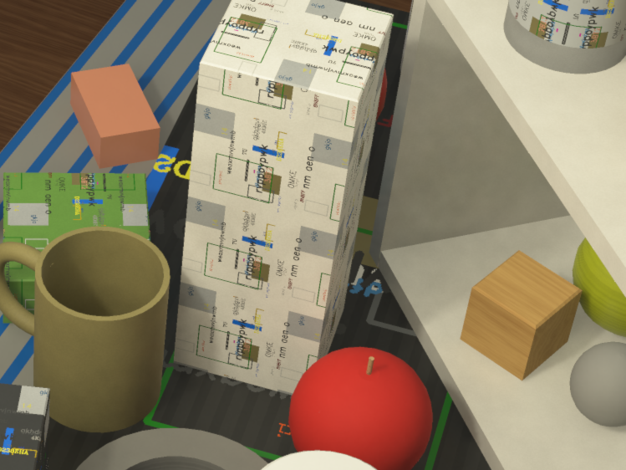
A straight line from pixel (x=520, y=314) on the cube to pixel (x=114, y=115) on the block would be 27.4 cm long.
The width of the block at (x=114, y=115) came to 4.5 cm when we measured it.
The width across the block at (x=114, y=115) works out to 4.5 cm.
